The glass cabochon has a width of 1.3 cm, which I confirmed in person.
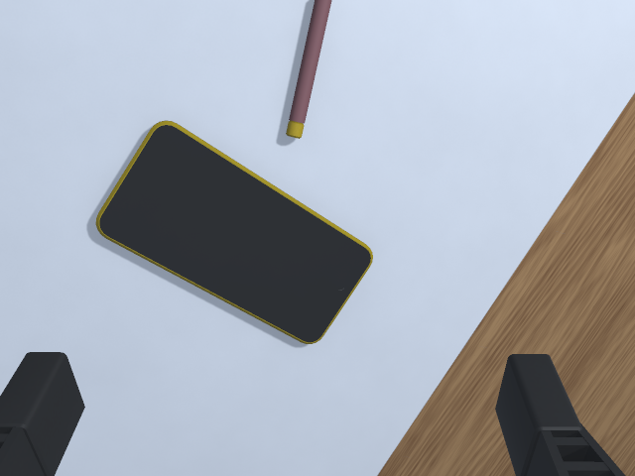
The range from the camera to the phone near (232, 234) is 31.9 cm.
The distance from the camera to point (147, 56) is 29.2 cm.
